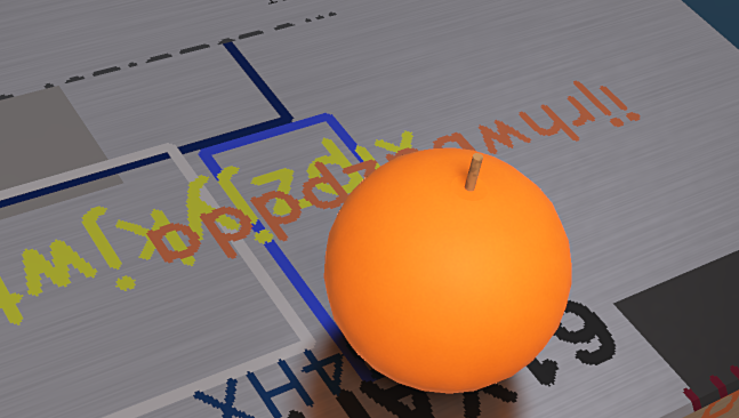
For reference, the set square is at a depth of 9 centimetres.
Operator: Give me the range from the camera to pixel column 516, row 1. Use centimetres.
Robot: 48 centimetres.
